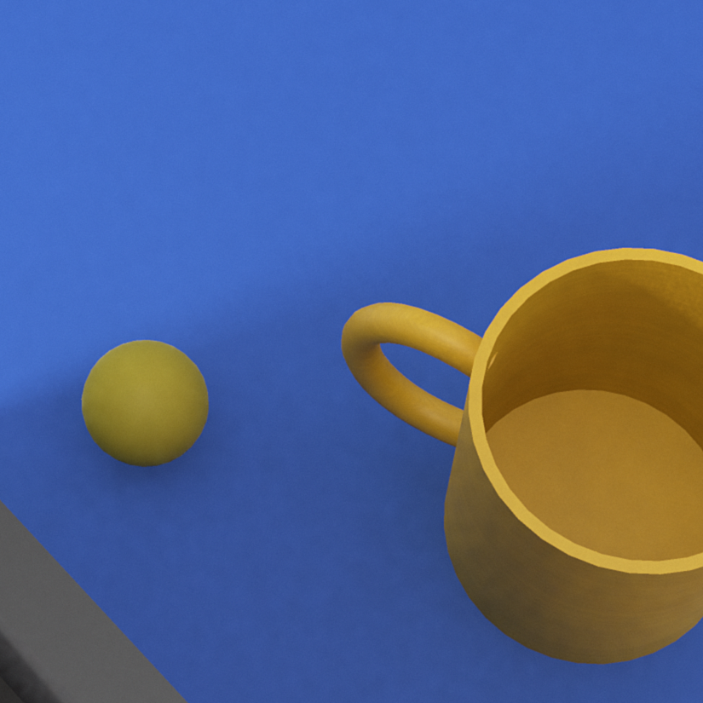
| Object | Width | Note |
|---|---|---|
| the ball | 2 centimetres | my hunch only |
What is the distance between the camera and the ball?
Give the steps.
True span ≈ 3.4 cm
Opposite edges: (82, 403), (208, 403)
Span in pixels = 208 − 82 = 126 px
Focal length ≈ 1960 px
Distance = focal length × true span / span in pixels = 1960 × 3.4 / 126 = 52.9 cm
